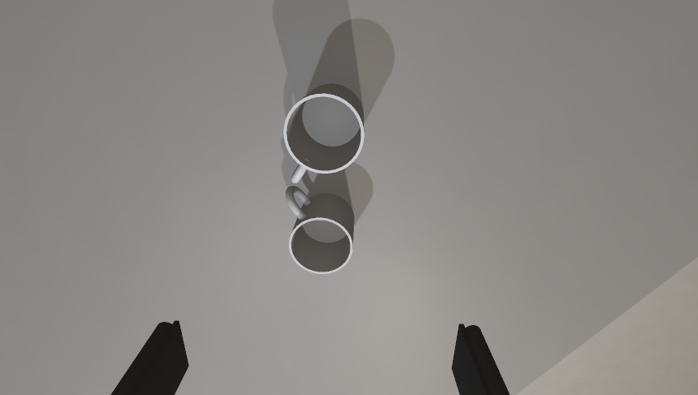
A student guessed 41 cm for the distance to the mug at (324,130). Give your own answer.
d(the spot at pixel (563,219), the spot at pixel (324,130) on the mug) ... 34.9 cm
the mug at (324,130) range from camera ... 46.7 cm
